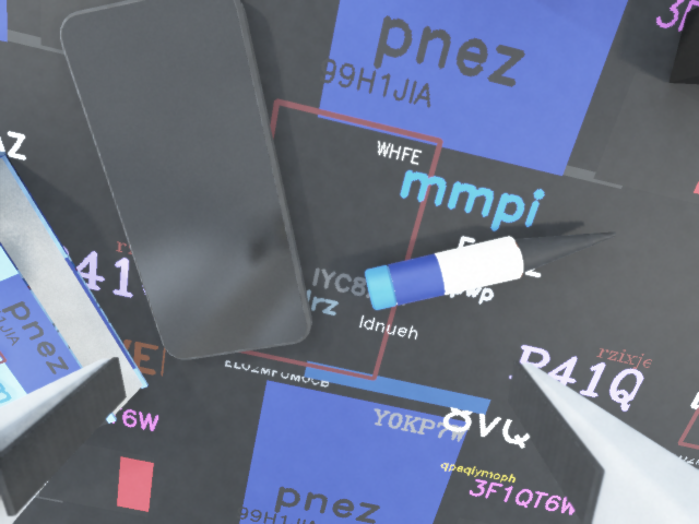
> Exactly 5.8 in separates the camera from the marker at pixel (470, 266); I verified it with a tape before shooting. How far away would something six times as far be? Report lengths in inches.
34.8 in.
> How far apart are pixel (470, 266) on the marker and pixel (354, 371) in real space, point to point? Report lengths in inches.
3 in.
